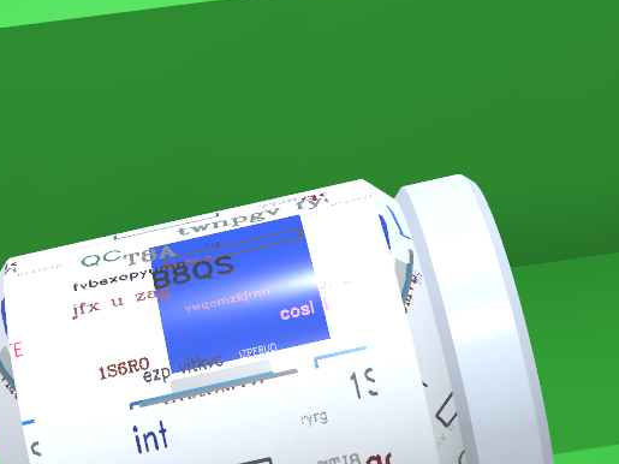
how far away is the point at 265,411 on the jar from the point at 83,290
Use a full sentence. In the real scene, the point at 265,411 on the jar and the point at 83,290 are separated by 4 centimeters, point to point.
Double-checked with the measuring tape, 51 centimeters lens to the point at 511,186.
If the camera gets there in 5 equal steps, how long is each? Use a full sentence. It works out to 10.2 centimeters.
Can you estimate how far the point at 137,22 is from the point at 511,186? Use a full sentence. In the real scene, the point at 511,186 and the point at 137,22 are separated by 12 centimeters, point to point.
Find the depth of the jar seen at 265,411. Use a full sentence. Along the camera's viewing axis, the jar seen at 265,411 is 34.8 centimeters out.
